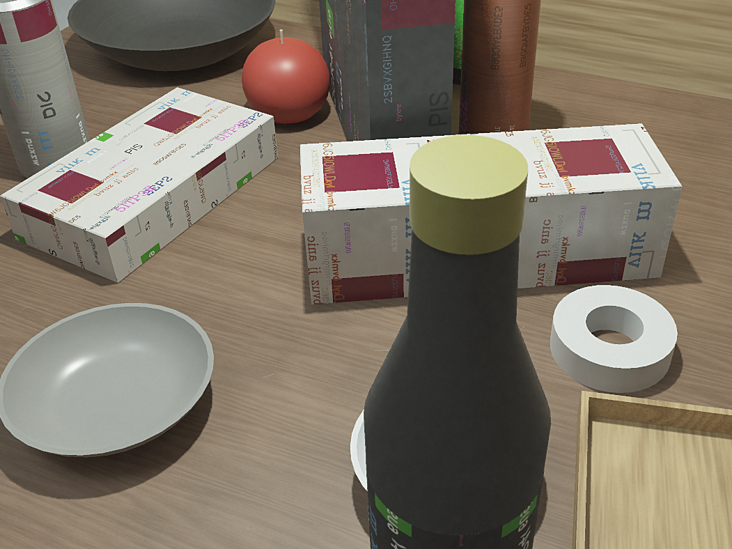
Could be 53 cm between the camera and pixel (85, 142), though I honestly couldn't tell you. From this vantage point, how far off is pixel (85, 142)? Roughly 64.3 cm
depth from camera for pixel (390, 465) Roughly 26.3 cm
